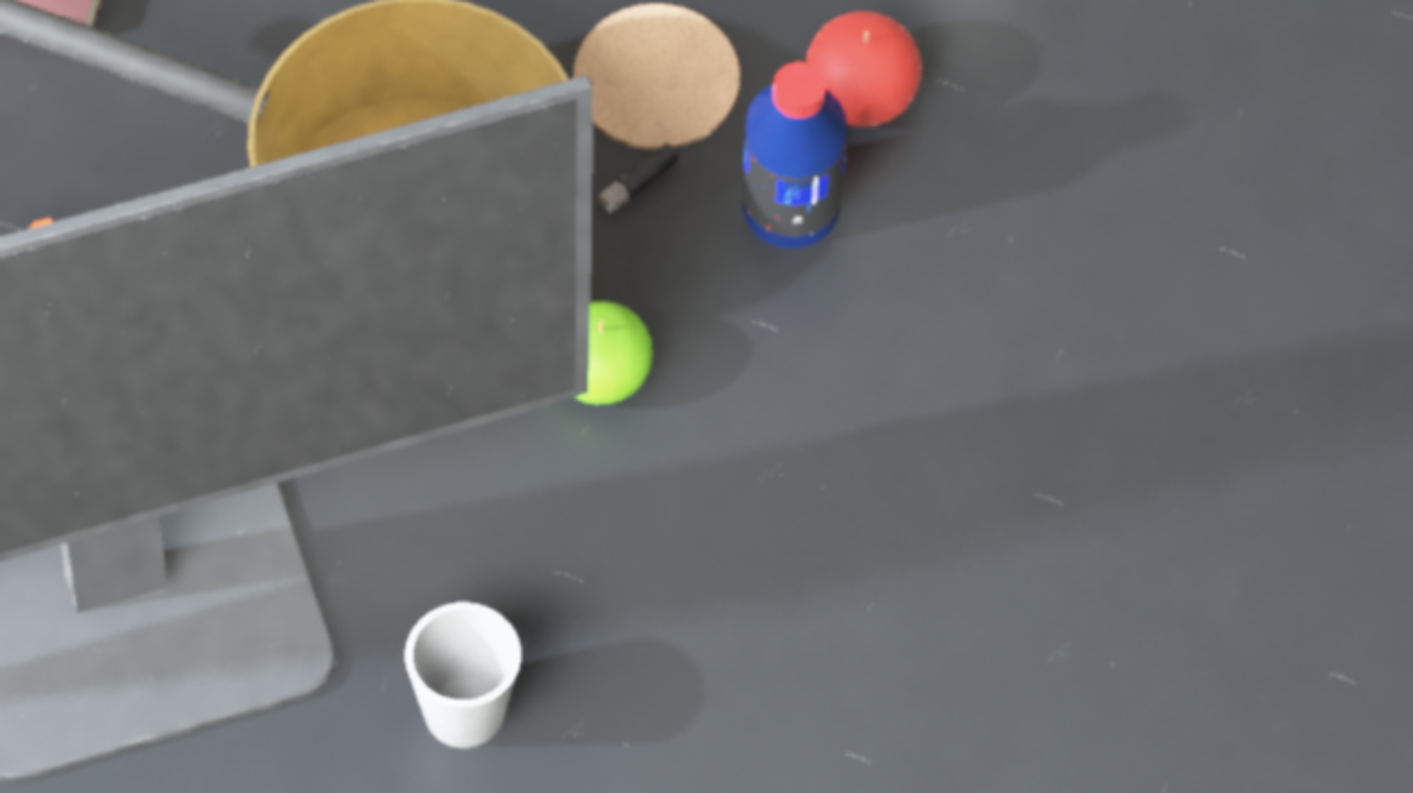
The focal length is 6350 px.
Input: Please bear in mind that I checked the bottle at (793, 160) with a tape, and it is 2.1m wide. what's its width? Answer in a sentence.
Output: I think there's been a mix-up: it looks like 0.06m, not 2.1m.
